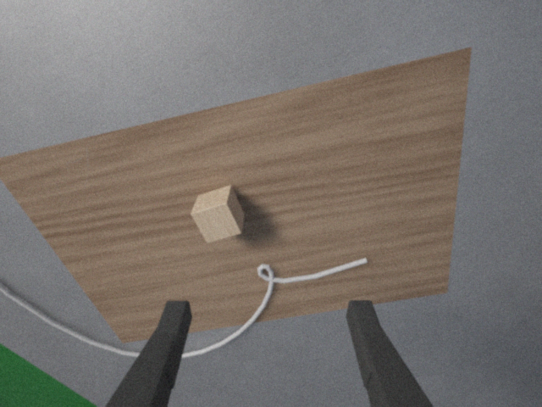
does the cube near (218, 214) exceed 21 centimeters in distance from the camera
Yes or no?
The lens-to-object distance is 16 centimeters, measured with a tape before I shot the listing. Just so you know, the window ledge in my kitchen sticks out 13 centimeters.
No.
